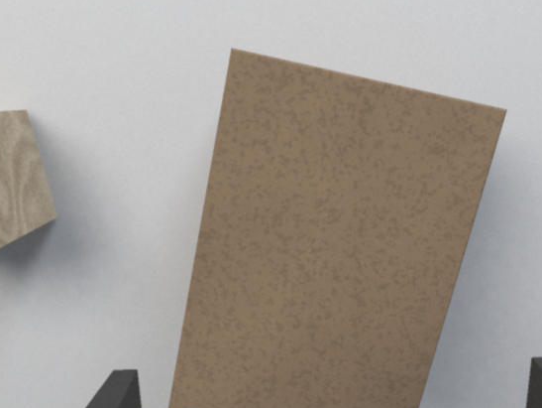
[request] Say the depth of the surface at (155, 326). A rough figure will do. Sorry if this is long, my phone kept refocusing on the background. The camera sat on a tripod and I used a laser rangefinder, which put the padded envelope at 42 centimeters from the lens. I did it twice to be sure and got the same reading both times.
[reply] 27 centimeters
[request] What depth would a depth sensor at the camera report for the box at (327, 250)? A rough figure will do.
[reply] 19 centimeters
